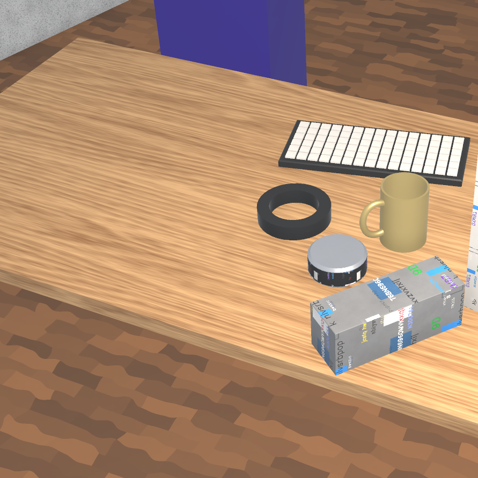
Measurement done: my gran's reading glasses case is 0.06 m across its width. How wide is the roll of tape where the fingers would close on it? 0.11 m
